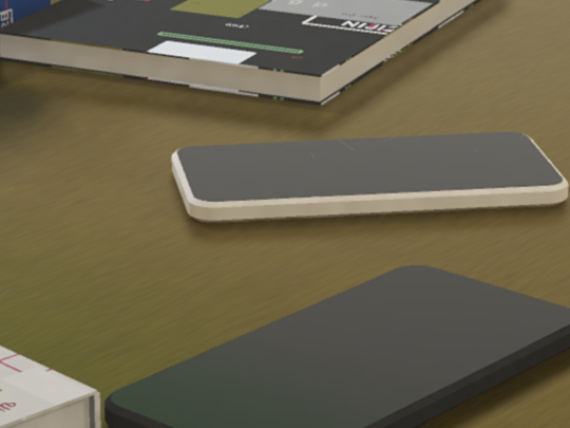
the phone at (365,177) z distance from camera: 90.1 cm.
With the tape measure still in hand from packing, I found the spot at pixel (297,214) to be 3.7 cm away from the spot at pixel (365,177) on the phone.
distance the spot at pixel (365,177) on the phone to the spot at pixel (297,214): 3.7 cm.
